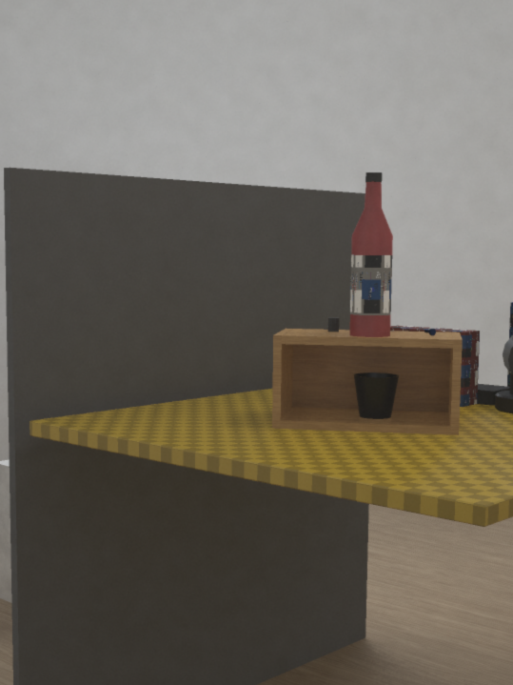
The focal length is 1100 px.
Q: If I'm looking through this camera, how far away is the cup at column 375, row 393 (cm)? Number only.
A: 207
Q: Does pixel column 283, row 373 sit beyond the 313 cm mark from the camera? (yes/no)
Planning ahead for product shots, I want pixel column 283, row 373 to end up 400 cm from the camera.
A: no
